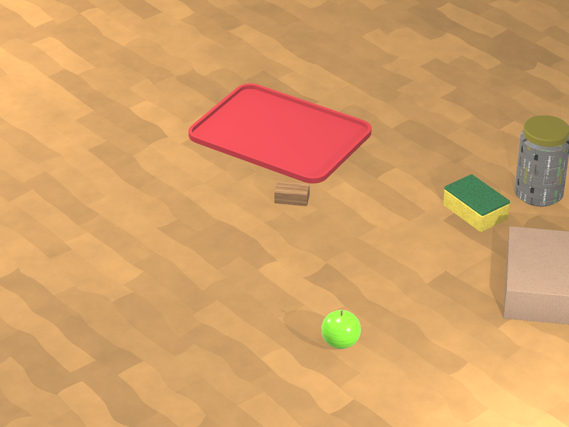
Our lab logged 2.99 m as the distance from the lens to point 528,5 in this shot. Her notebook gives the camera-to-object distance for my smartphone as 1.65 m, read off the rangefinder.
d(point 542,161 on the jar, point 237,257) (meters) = 0.48
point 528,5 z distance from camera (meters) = 2.99
